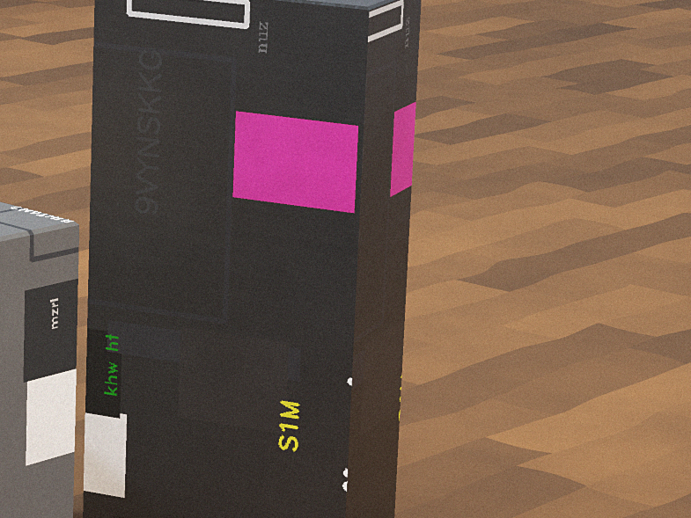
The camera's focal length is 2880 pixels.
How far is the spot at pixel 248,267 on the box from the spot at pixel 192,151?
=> 37 mm
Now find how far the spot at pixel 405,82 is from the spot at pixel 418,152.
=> 612 mm
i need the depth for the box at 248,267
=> 832 mm
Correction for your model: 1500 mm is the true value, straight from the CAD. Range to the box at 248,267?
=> 1500 mm
